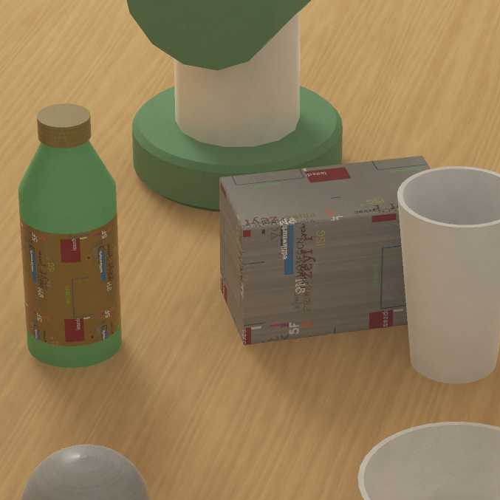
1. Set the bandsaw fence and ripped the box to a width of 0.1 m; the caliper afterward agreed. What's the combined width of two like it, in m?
Going by the figure you gave, it's 0.2 m.
